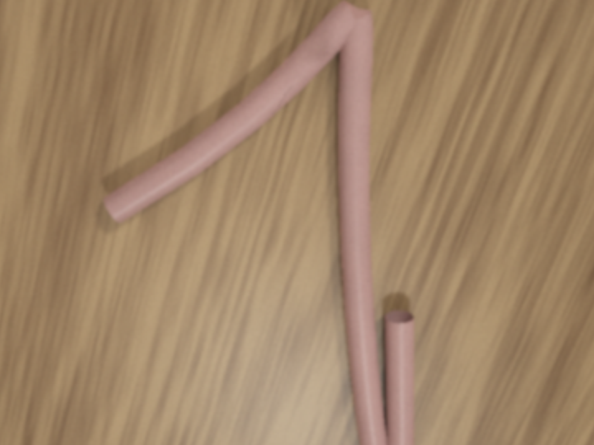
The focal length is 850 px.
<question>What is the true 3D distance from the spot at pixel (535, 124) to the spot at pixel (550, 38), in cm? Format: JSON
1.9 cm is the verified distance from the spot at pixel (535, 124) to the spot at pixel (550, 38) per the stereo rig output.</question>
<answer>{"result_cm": 1.9}</answer>
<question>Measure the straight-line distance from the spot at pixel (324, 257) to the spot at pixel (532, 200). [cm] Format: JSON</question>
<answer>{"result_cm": 5}</answer>
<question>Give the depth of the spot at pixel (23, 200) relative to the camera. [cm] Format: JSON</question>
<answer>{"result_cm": 19.3}</answer>
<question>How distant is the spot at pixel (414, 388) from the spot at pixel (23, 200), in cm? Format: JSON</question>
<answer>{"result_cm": 10.9}</answer>
